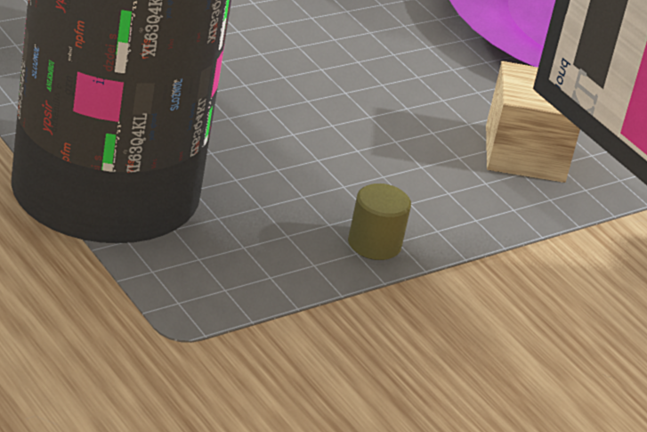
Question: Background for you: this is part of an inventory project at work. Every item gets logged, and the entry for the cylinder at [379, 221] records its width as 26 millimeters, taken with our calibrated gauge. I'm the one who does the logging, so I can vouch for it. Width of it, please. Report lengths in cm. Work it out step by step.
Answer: Real size ≈ 2.6 cm (given)
Answer: 2.6 cm
